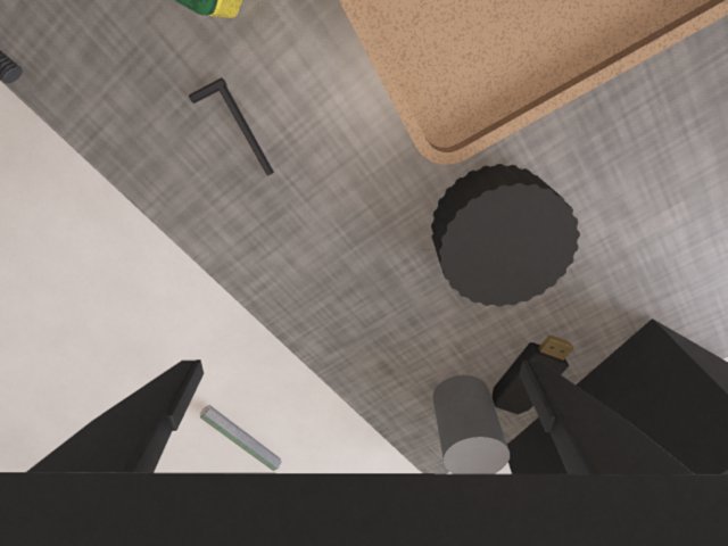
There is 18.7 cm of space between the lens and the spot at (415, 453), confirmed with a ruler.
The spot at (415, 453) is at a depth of 18.7 cm.
